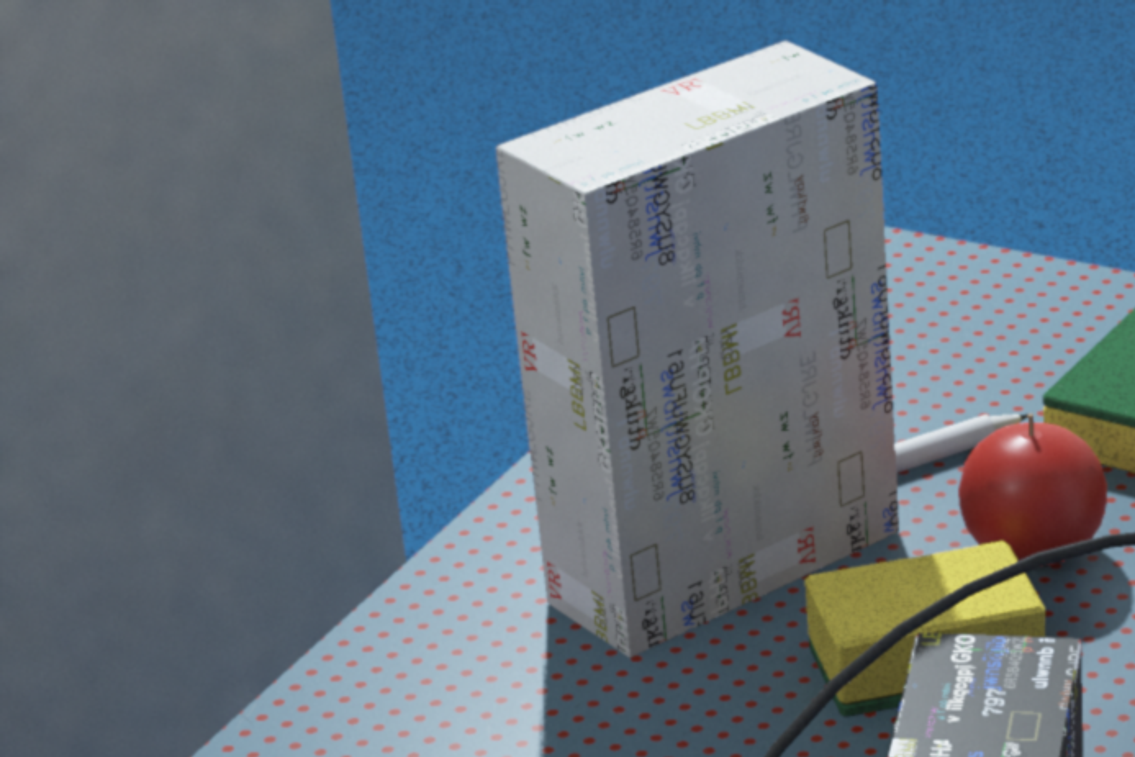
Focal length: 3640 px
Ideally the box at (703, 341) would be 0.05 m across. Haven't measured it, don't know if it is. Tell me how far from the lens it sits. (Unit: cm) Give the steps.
Real span ≈ 16.5 cm
Opposite edges: (520, 370), (888, 328)
Span in pixels = √((888 − 520)² + (370 − 328)²) = 370 px
Distance from the camera = focal length × real span / span in pixels = 3640 × 16.5 / 370 = 162.3 cm
